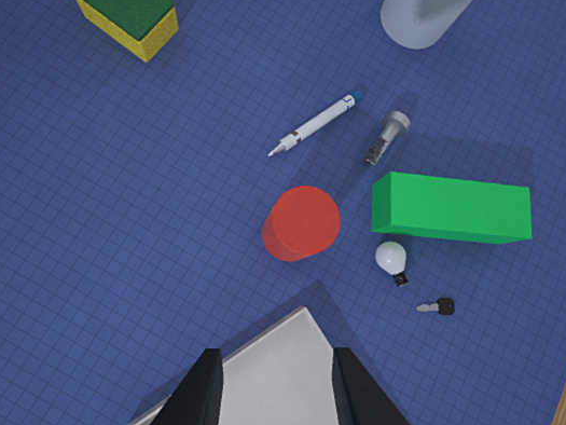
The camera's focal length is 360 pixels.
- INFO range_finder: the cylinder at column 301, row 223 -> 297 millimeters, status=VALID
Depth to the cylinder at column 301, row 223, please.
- 297 millimeters
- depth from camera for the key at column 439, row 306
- Approximately 387 millimeters
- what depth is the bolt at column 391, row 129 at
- Approximately 399 millimeters
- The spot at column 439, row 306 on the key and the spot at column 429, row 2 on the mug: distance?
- Approximately 320 millimeters
